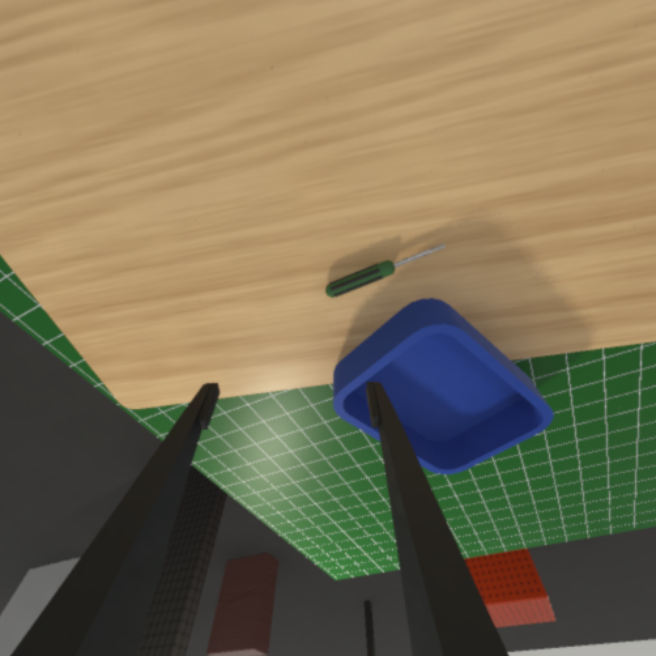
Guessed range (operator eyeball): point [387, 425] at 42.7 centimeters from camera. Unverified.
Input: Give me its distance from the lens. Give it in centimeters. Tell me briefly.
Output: Somewhere near 10.3 cm.
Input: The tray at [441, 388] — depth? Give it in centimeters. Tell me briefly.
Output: Close to 30.1 cm.
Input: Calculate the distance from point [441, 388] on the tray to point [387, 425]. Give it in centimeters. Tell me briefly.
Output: Around 21.6 cm, point to point.
